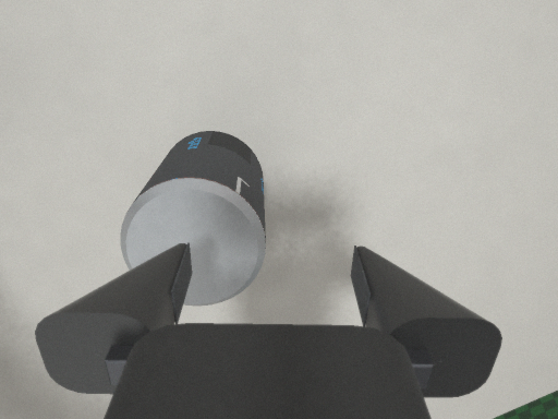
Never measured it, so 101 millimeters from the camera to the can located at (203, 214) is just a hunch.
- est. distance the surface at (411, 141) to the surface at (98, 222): 244 millimeters.
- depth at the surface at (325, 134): 303 millimeters.
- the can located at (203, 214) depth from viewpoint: 204 millimeters.
